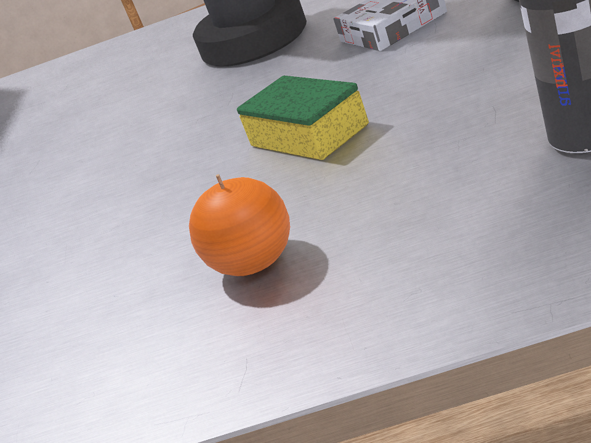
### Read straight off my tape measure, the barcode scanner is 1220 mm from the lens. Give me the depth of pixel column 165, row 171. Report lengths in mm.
794 mm

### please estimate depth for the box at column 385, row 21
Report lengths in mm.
854 mm

